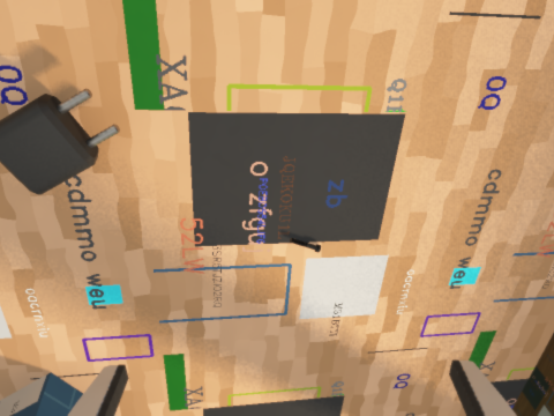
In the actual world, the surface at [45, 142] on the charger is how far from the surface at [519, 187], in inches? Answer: 10.2 in
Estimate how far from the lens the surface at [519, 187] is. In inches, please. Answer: 10.5 in
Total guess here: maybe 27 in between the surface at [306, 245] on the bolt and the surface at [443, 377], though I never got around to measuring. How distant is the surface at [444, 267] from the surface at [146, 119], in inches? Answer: 8.2 in
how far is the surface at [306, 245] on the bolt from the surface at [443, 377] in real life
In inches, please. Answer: 7.5 in
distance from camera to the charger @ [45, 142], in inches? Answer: 7.7 in
